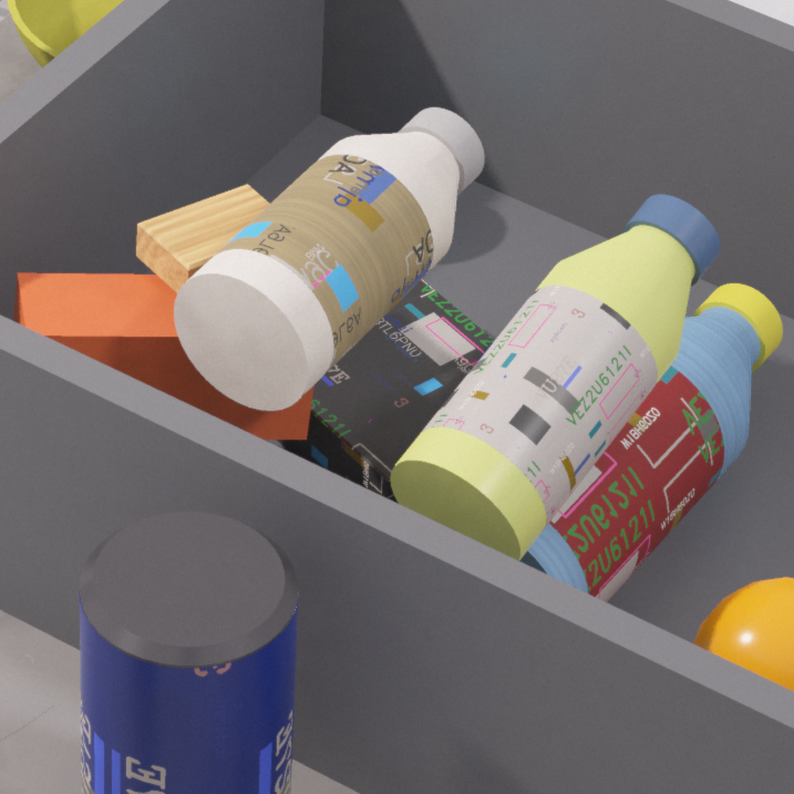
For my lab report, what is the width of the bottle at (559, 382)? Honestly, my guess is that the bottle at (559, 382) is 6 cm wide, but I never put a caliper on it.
About 5 cm.
